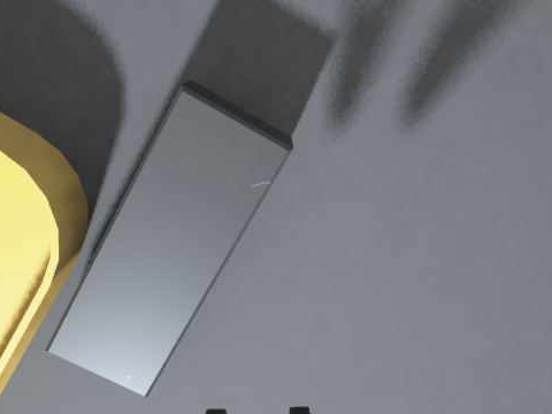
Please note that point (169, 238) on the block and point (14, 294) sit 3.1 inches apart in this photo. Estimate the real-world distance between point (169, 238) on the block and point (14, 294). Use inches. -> 3.1 inches
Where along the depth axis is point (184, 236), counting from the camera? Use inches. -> 7.7 inches
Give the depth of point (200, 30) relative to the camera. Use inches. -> 7.8 inches
